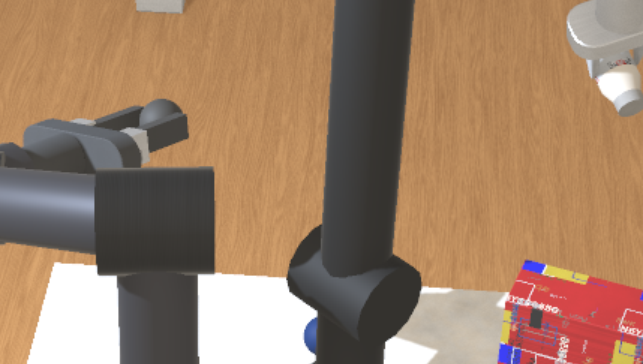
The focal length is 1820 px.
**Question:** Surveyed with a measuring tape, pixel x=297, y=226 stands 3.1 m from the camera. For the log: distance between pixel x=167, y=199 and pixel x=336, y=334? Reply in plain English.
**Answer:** The straight-line distance between pixel x=167, y=199 and pixel x=336, y=334 is 0.44 m.

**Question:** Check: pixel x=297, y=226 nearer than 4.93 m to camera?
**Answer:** yes

